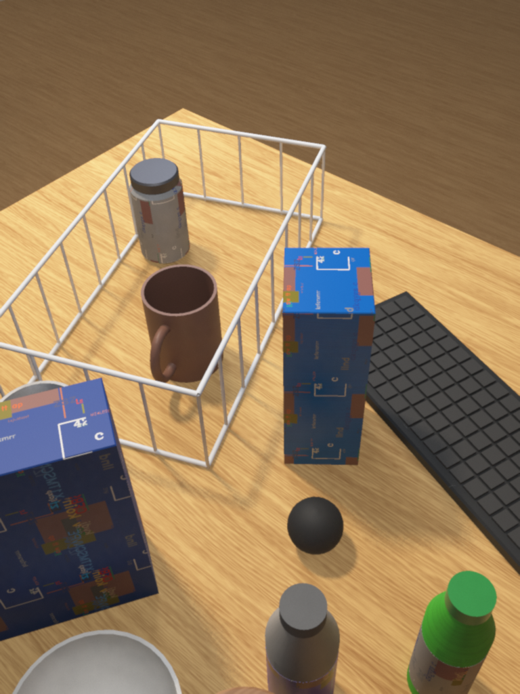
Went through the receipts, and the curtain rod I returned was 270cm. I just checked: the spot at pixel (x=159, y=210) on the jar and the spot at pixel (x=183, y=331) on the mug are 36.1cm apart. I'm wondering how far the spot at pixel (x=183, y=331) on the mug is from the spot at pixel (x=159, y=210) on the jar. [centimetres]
36.1 cm
